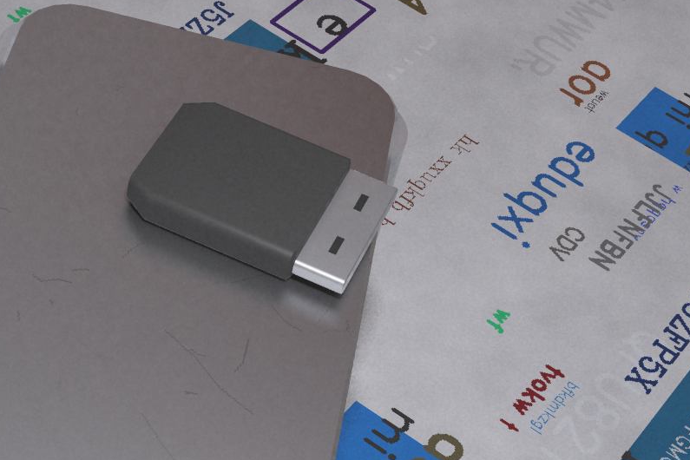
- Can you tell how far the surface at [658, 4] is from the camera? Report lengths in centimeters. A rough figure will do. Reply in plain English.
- Along the camera's viewing axis, the surface at [658, 4] is 78 centimeters out.
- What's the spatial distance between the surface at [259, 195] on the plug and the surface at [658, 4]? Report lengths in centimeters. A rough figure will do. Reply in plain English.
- Measured in 3D, the distance from the surface at [259, 195] on the plug to the surface at [658, 4] is 41 centimeters.
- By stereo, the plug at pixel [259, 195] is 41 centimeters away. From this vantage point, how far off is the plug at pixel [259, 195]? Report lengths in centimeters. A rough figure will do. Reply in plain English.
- The distance between the lens and the plug at pixel [259, 195] is 41 centimeters.
